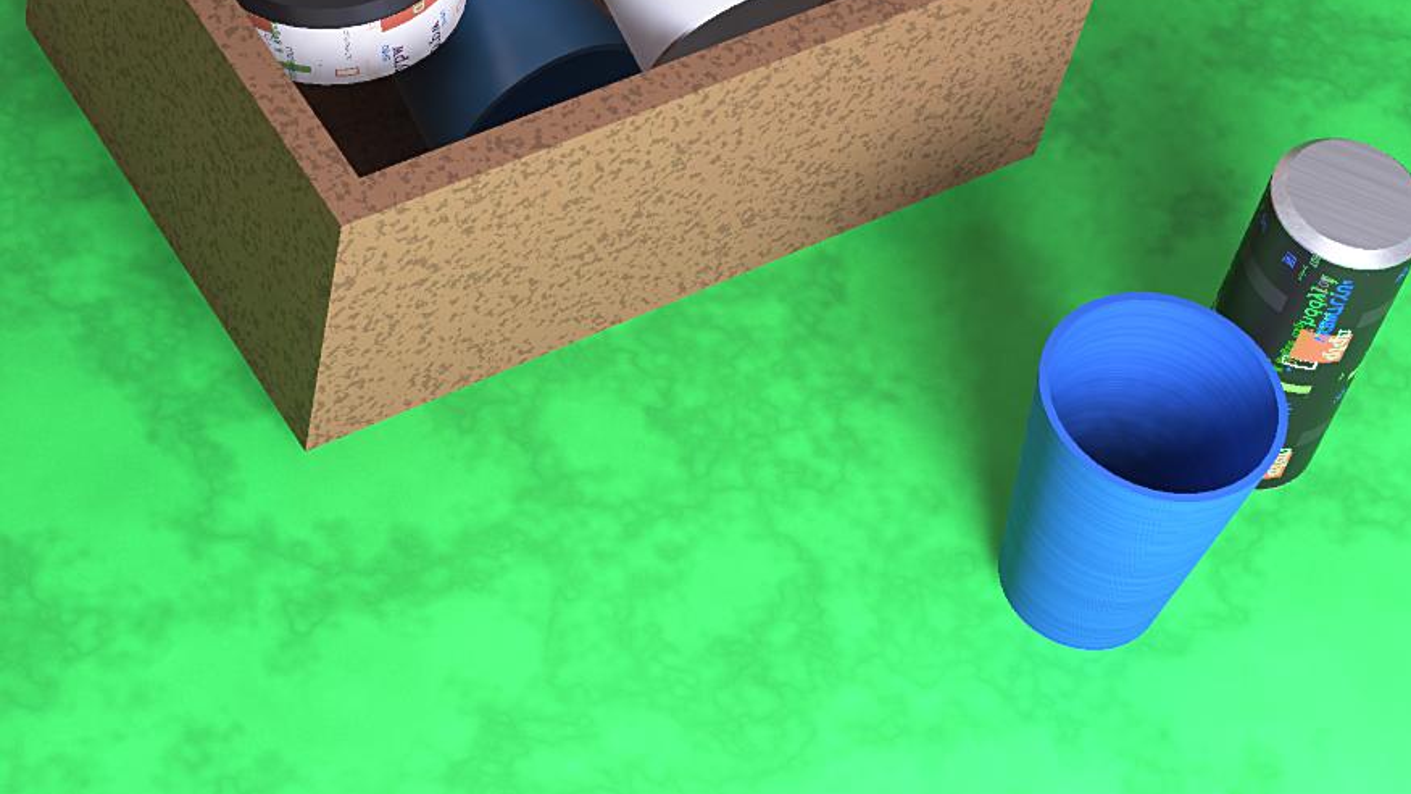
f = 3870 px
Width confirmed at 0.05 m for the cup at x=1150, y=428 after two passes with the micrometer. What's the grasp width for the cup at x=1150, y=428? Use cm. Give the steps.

Real span ≈ 5.0 cm, as given
Answer: 5.0 cm
